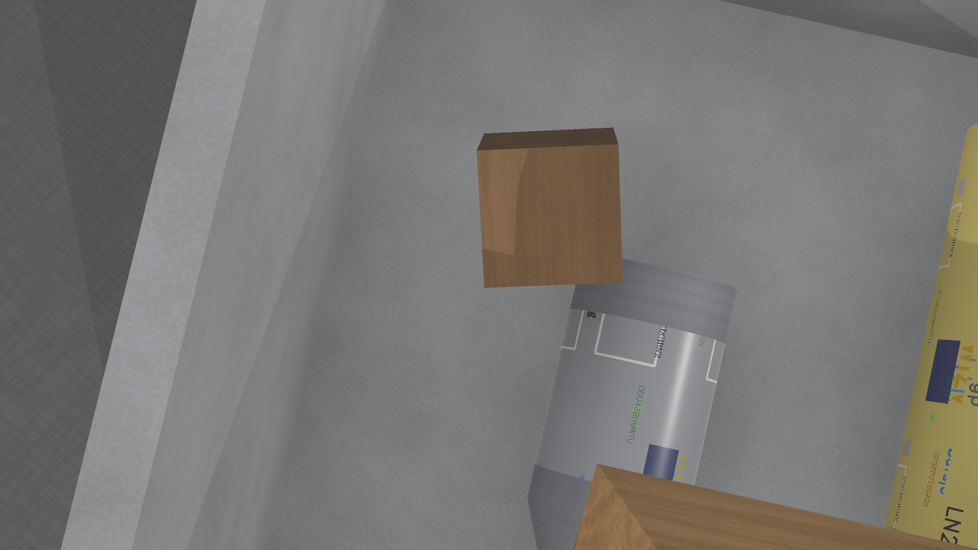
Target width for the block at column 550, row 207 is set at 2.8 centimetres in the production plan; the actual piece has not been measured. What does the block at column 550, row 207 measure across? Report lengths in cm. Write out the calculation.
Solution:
Depth ~ 32.9 cm
Edge pixels: (480, 211), (619, 204)
Apparent size = sqrt((619 - 480)**2 + (211 - 204)**2) = 139 px
Focal length ~ 1380 px
Physical size = depth * apparent size / focal length = 32.9 * 139 / 1380 = 3.3 cm
